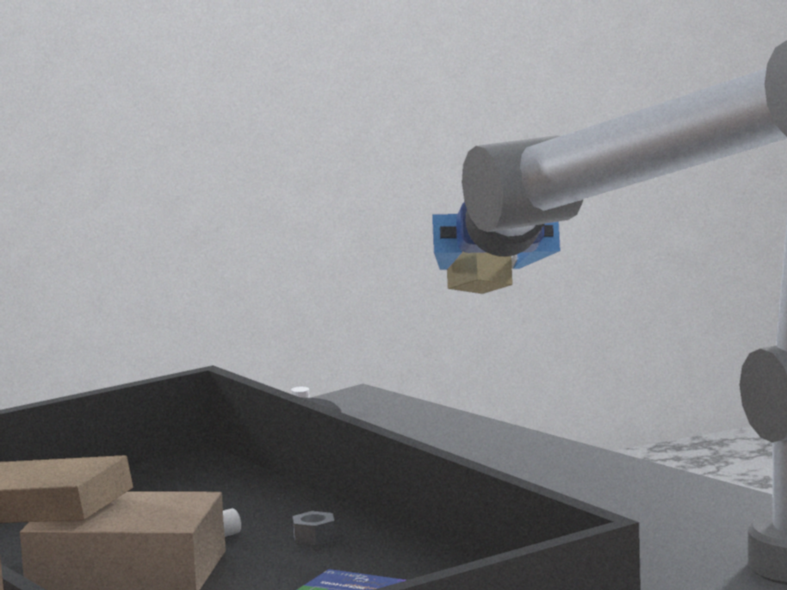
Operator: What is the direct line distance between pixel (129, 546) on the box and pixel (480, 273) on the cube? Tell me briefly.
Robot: My estimate is 0.53 m.
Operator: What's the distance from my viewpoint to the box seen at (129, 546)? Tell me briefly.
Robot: 1.81 m.
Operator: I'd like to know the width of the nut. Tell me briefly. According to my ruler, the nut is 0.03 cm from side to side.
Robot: That 0.03 cm doesn't fit this picture. I'd estimate 0.03 m.
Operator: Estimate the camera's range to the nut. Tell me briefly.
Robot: Approximately 1.91 m.
